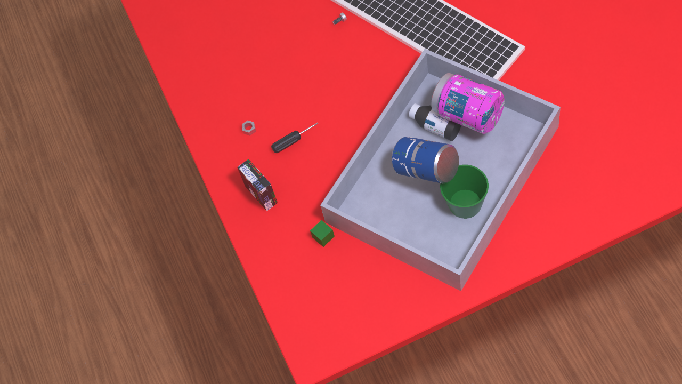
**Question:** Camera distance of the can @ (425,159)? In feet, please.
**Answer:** 6.8

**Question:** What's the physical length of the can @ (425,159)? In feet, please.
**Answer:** 0.4

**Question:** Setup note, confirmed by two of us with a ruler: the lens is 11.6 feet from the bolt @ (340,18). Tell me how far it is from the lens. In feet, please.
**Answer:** 11.6

